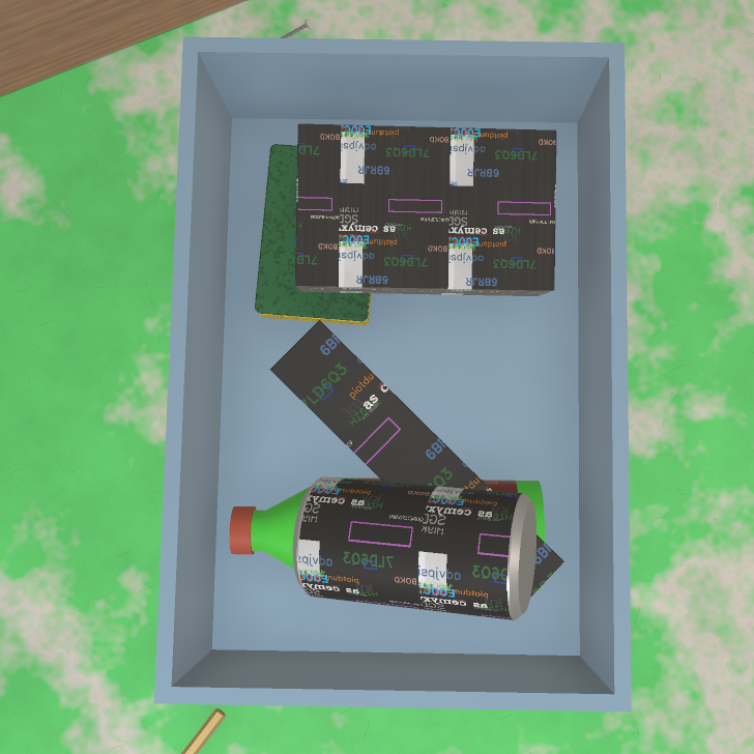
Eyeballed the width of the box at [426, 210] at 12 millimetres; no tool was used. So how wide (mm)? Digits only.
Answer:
101
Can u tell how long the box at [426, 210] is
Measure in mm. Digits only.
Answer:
156
